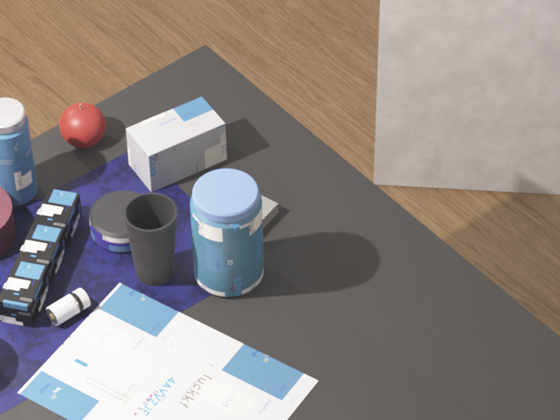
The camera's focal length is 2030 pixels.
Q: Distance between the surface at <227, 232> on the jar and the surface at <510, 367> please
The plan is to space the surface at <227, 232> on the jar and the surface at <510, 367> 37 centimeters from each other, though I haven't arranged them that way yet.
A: ~38 centimeters
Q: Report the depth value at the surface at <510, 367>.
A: ~248 centimeters
